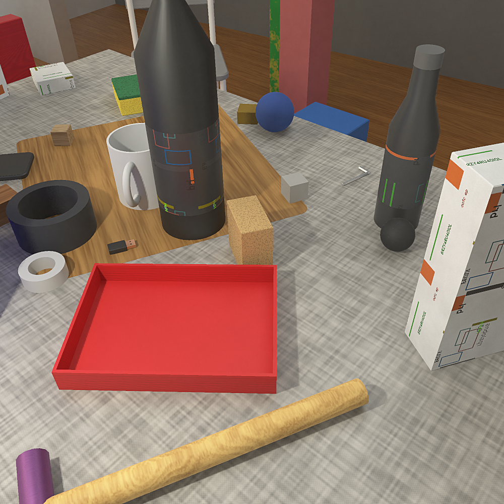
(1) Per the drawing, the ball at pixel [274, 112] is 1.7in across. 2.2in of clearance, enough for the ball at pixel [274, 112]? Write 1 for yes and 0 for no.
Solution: 1
